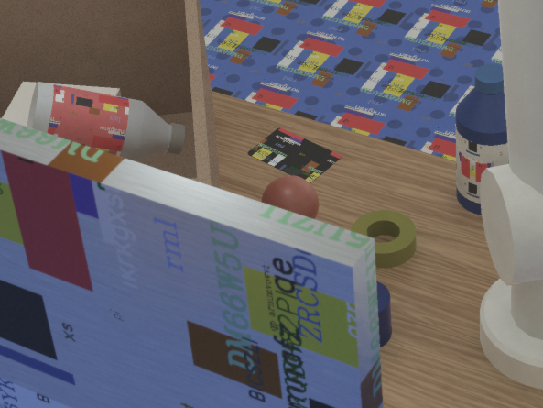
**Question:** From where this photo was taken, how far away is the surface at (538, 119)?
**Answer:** Roughly 1.25 meters

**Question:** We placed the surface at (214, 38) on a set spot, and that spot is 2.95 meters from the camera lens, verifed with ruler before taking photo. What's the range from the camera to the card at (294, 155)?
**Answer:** Roughly 1.53 meters

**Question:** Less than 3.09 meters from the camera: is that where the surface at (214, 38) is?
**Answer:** Yep

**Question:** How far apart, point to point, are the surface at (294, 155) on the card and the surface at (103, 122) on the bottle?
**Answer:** Roughly 0.22 meters

